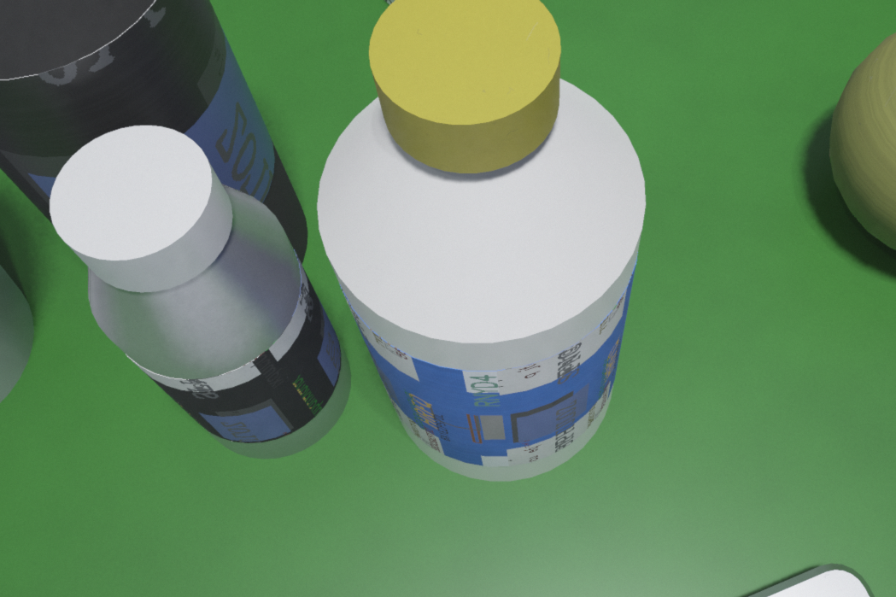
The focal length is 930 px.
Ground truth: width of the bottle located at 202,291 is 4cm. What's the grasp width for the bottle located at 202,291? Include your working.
Real size = 4.0 cm (your figure)
No estimate is needed, so the answer is 4.0 cm.
